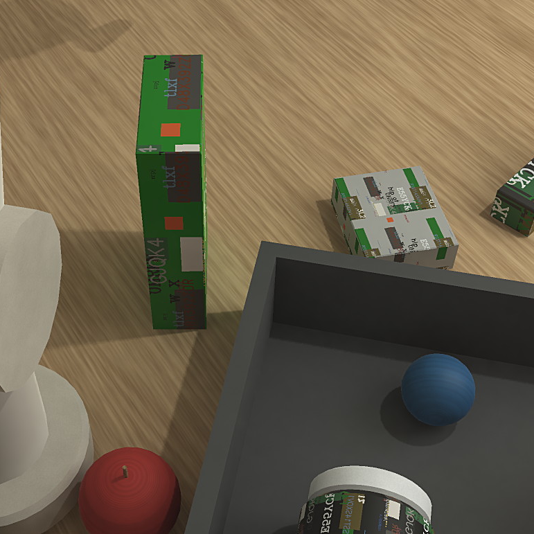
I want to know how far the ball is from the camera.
approximately 59.2 cm

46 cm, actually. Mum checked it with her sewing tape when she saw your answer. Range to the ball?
46 cm

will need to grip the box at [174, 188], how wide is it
approximately 3.2 cm

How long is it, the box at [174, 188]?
approximately 15.2 cm

